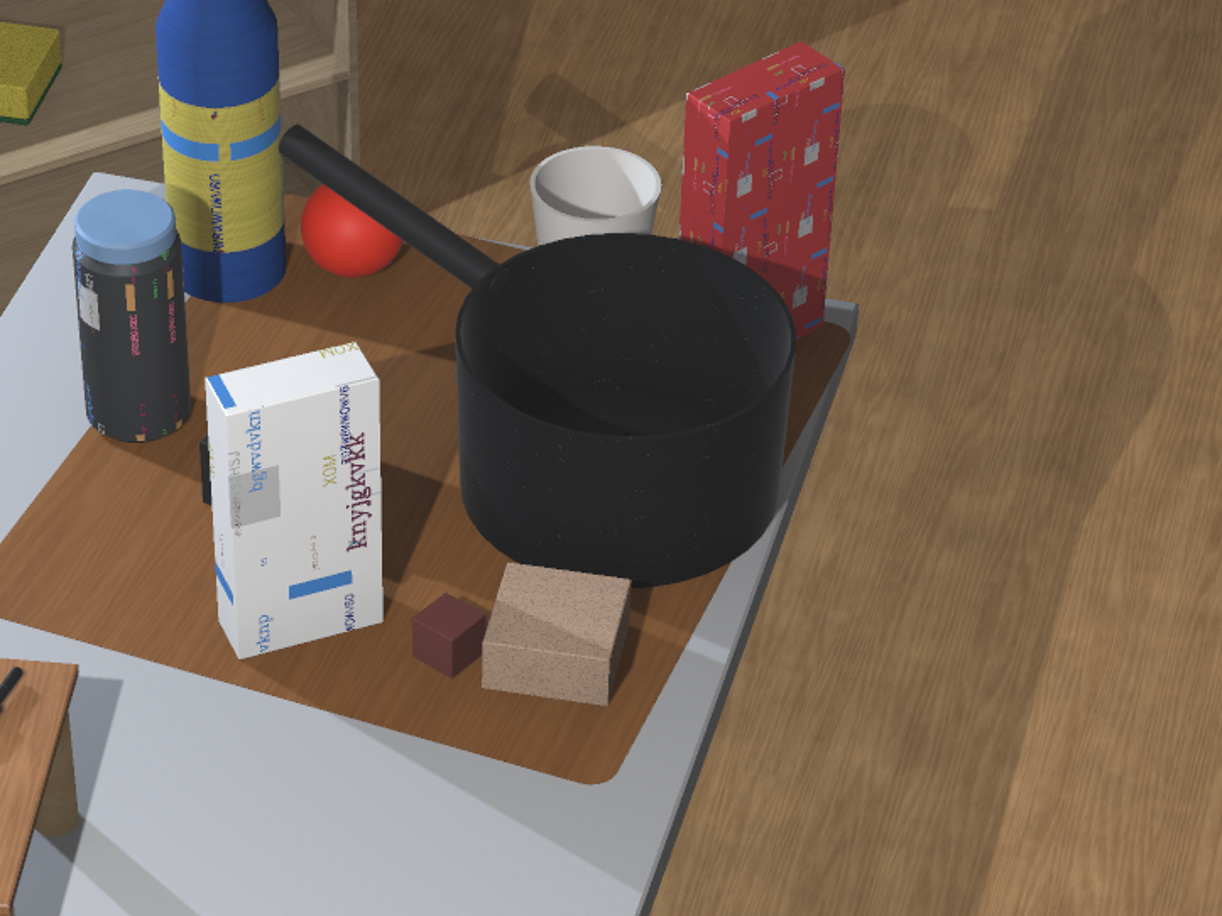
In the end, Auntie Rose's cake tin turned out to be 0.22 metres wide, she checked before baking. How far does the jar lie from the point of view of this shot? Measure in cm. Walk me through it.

Actual size ≈ 15.8 cm
Endpoints: (123, 189), (138, 441)
Size in the image = √((138 − 123)² + (441 − 189)²) = 252 px
Focal length ≈ 3660 px
Distance = focal length × actual size / size in the image = 3660 × 15.8 / 252 = 229.5 cm
